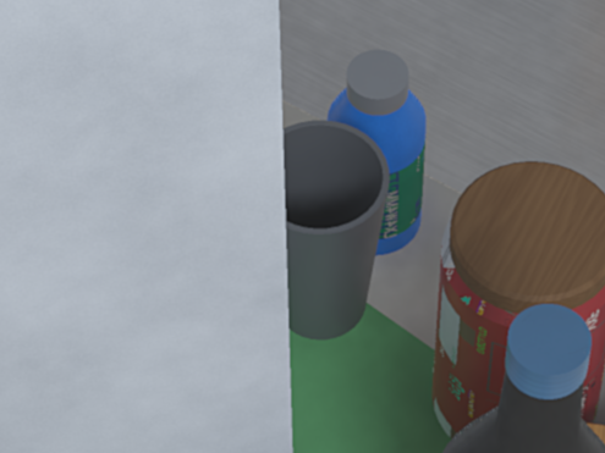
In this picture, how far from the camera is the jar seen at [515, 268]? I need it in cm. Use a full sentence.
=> The range from the camera to the jar seen at [515, 268] is 106.8cm.
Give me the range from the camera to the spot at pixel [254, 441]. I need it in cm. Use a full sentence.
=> The spot at pixel [254, 441] has a depth from the camera of 95.6cm.
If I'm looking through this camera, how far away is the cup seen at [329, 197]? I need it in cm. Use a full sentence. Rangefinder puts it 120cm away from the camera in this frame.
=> Seen from the camera, the cup seen at [329, 197] lies at a depth of 120cm.
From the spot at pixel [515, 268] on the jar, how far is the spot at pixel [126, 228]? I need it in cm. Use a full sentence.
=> The spot at pixel [515, 268] on the jar and the spot at pixel [126, 228] are 29.4cm apart.
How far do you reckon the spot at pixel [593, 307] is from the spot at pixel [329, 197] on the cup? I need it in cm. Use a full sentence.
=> In the real scene, the spot at pixel [329, 197] on the cup and the spot at pixel [593, 307] are separated by 17.8cm, point to point.
